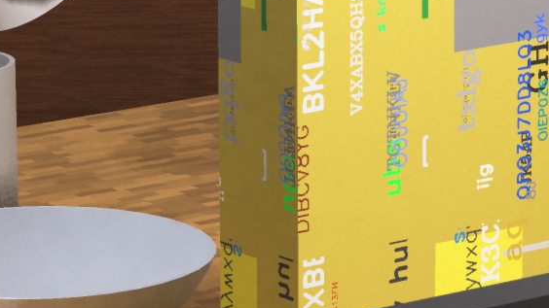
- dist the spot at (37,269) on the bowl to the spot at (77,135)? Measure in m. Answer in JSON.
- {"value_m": 0.4}
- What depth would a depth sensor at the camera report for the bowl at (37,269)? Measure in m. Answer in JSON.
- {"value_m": 2.12}
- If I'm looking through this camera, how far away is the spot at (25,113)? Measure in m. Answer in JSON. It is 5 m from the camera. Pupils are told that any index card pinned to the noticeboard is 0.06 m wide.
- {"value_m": 5}
